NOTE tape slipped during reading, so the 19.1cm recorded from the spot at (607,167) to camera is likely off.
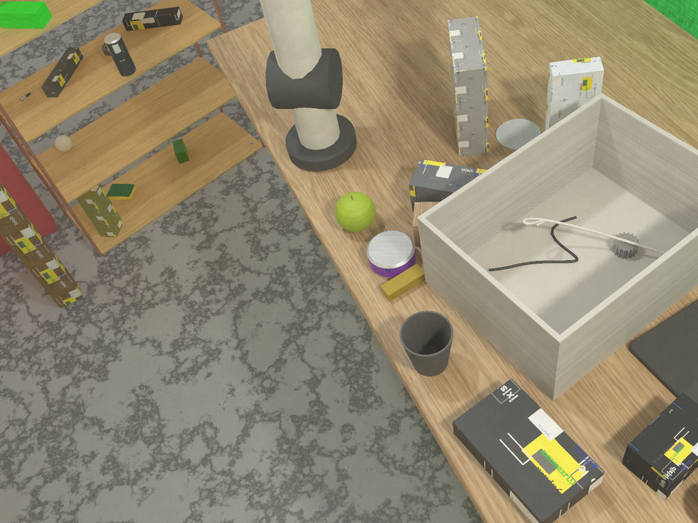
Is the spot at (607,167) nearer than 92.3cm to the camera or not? No
